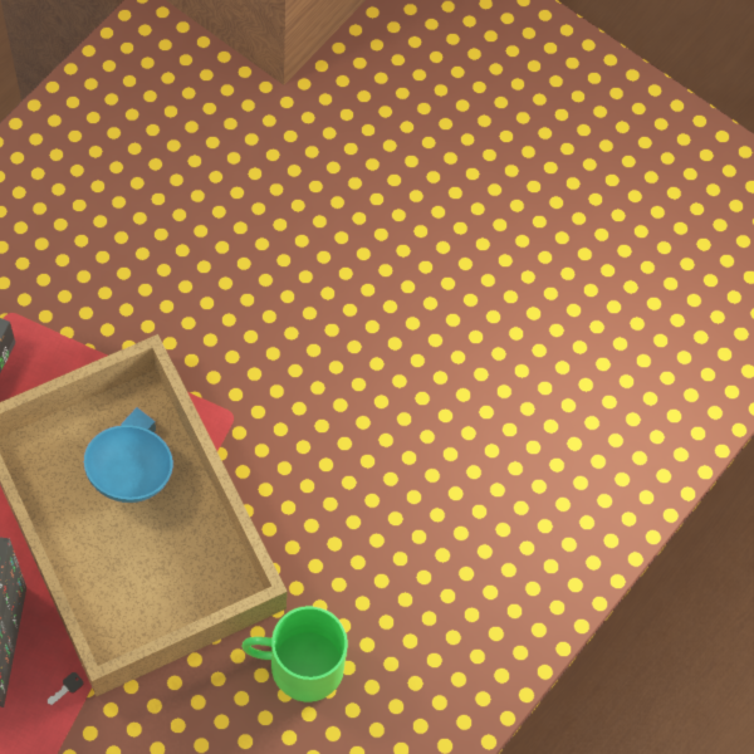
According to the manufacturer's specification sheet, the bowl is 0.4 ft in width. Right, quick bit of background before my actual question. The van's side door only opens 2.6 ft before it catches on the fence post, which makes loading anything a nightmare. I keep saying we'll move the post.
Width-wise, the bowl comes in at 0.4 ft.
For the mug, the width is 0.4 ft.
